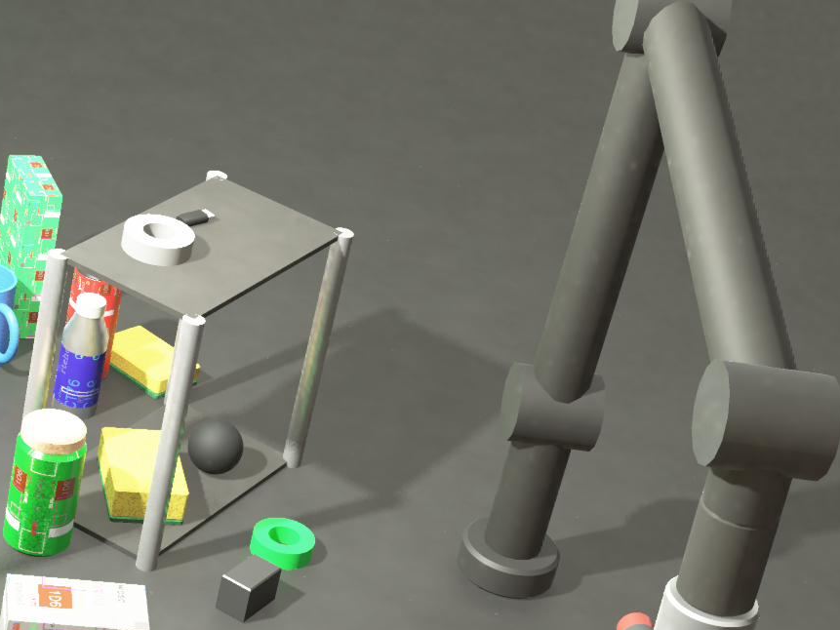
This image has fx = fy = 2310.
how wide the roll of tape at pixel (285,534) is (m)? approx. 0.06 m
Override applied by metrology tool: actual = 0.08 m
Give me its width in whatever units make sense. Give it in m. 0.08 m
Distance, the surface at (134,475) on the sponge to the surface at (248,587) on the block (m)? approx. 0.25 m
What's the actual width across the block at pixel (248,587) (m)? approx. 0.06 m
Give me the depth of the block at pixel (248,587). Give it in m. approx. 2.86 m
